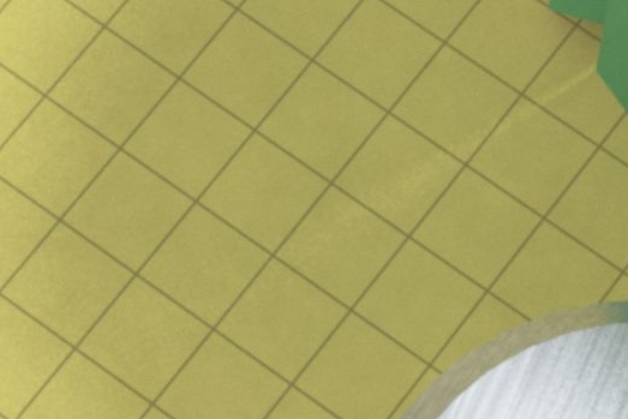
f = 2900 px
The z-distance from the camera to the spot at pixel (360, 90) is 458 millimetres.
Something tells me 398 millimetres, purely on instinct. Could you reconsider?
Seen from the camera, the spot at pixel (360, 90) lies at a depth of 458 millimetres.
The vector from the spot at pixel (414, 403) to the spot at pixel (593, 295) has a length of 134 millimetres.
